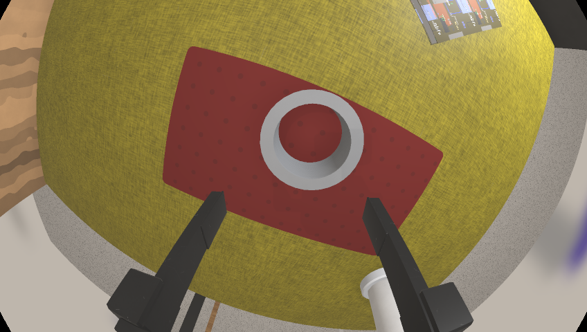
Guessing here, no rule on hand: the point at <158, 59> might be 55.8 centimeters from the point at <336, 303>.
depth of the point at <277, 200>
Its depth is about 27.5 centimeters.
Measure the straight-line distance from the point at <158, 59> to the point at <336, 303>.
Roughly 55 centimeters.
